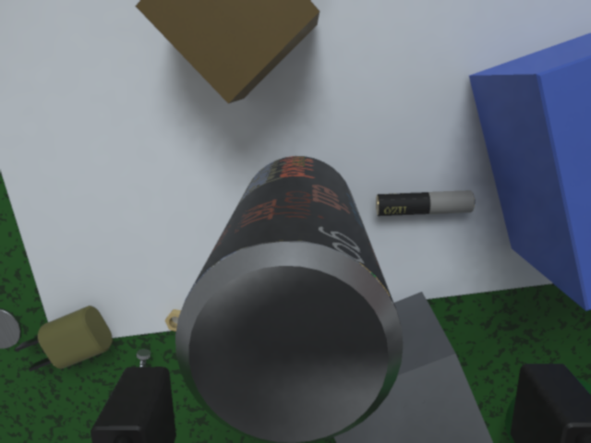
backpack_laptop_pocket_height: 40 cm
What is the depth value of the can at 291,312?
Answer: 10.8 cm.
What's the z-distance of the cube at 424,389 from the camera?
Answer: 19.9 cm.
